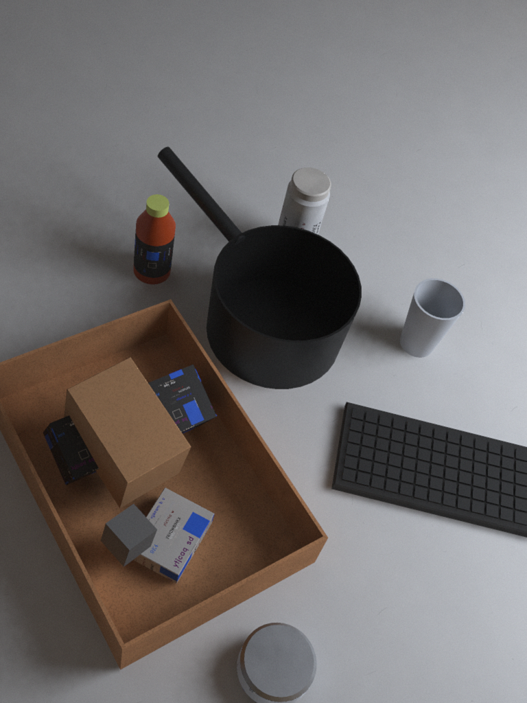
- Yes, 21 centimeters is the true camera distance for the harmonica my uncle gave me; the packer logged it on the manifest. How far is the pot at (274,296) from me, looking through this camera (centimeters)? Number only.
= 128.5
